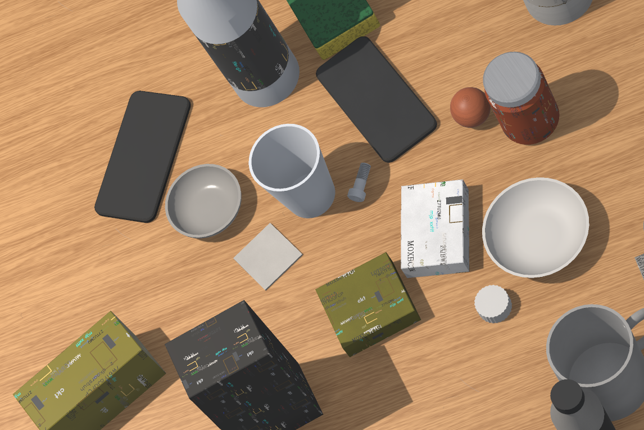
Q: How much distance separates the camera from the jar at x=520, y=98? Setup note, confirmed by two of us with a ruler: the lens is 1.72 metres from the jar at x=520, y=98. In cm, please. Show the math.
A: Depth ≈ 172.0 cm, as given
So the depth is 172.0 cm.
